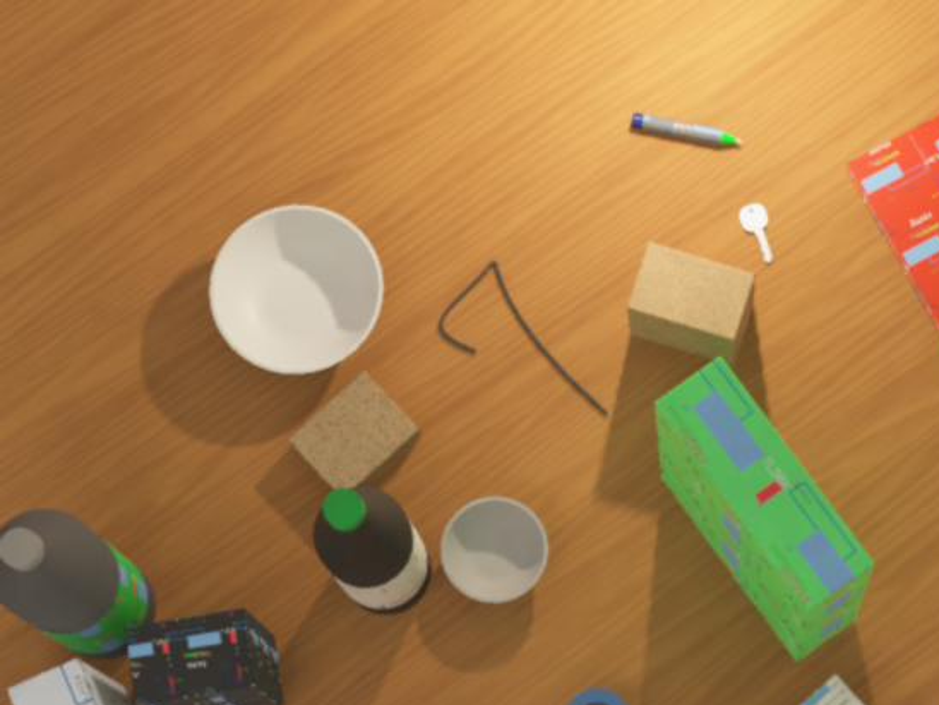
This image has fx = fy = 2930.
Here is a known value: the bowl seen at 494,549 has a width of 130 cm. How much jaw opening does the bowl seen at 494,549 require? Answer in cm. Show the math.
130 cm can't be right, so I'll go by the picture.
Depth: about 247.2 cm
Opposite edges: (441, 549), (547, 549)
Apparent size = 547 - 441 = 106 px
True size = depth * apparent size / focal length = 247.2 * 106 / 2930 = 8.9 cm
